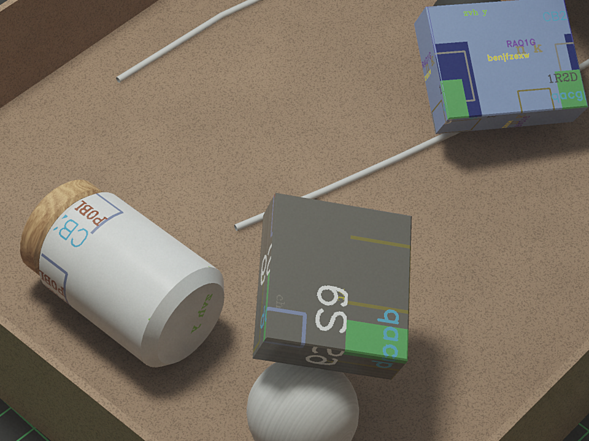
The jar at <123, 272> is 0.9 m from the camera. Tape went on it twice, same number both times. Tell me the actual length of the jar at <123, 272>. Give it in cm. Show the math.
Distance = 90.0 cm (your figure)
Endpoints: (37, 204), (206, 336)
Size in pixels = sqrt((206 - 37)^2 + (336 - 204)^2) = 214 px
Focal length ≈ 1680 px
Physical size = distance * size in pixels / focal length = 90.0 * 214 / 1680 = 11.5 cm
